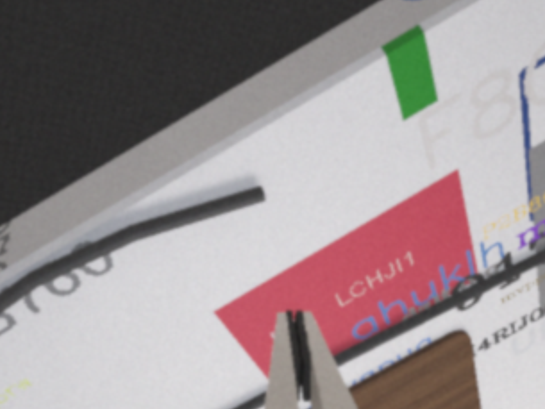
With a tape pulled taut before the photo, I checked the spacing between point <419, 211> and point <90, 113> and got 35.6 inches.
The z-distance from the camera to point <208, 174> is 7.3 inches.
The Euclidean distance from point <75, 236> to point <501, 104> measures 7.2 inches.
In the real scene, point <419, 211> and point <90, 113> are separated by 35.6 inches, point to point.
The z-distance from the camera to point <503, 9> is 7.6 inches.
